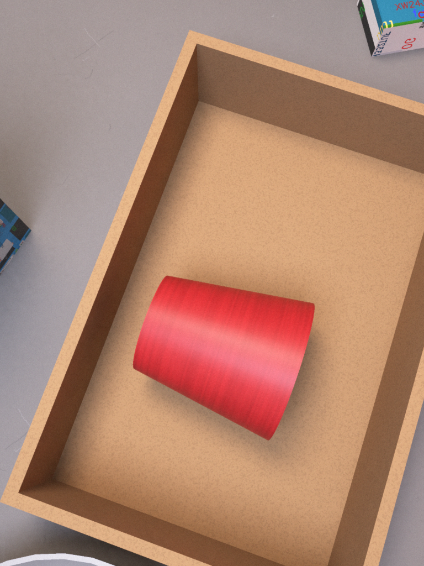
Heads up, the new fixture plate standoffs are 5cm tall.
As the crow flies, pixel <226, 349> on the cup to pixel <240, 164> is 16cm.
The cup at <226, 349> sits 33cm from the camera.
